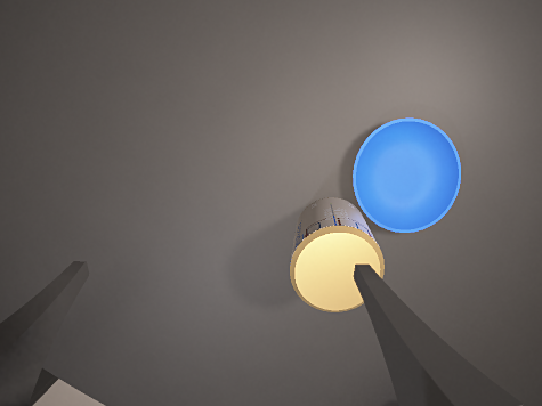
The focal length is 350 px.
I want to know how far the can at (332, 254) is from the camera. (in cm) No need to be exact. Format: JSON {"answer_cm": 26}
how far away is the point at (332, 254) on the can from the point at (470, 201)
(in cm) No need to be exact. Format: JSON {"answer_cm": 20}
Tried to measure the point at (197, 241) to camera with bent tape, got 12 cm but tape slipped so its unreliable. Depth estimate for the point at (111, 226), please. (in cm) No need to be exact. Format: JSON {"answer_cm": 40}
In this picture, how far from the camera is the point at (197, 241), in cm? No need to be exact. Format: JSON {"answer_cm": 39}
